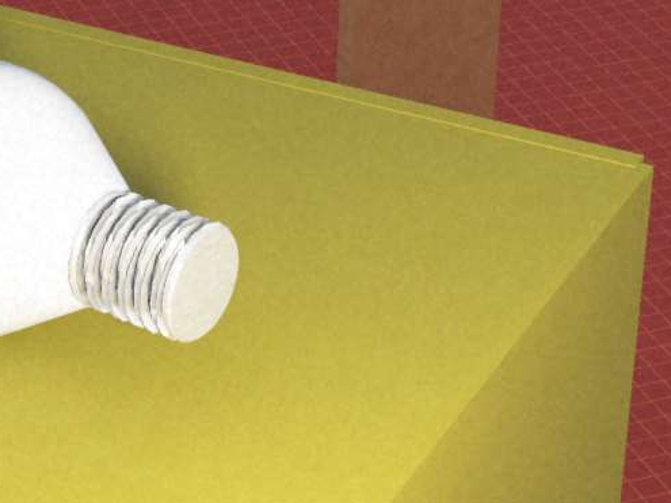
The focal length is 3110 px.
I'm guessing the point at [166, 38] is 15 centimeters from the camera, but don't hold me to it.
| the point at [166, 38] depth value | 346.6 centimeters. |
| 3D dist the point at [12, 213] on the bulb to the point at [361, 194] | 12 centimeters. |
